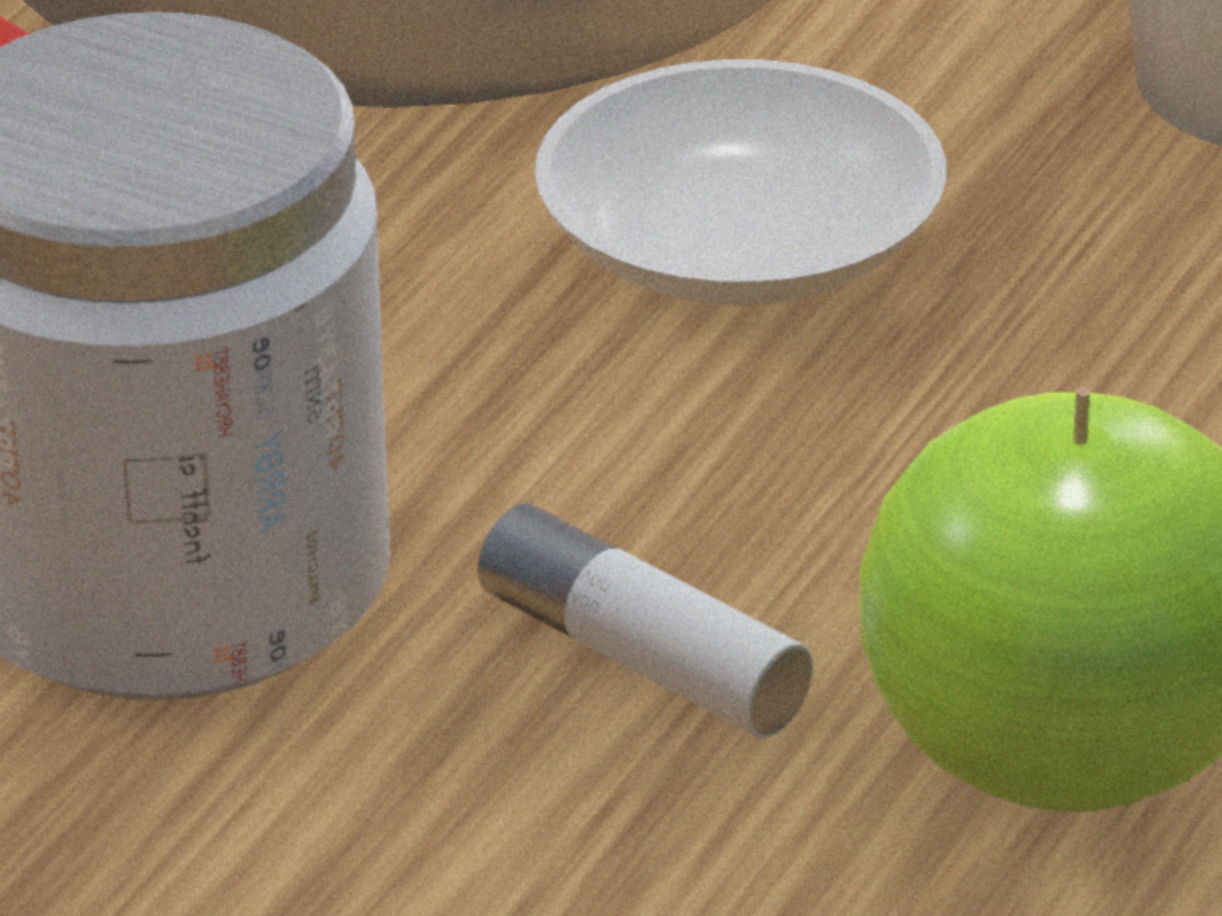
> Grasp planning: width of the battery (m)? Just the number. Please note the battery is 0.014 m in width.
0.014
